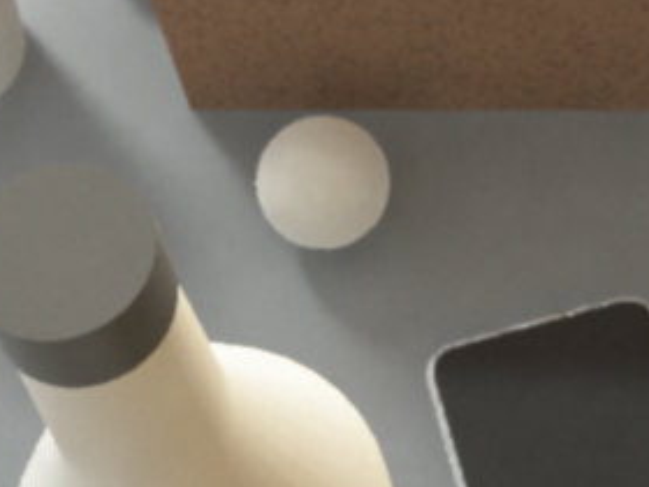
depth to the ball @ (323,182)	0.63 metres
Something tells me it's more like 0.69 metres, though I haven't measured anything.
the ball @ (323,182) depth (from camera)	0.63 metres
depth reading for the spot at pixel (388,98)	0.67 metres
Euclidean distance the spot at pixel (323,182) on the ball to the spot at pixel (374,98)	0.06 metres
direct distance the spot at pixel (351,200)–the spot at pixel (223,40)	0.07 metres
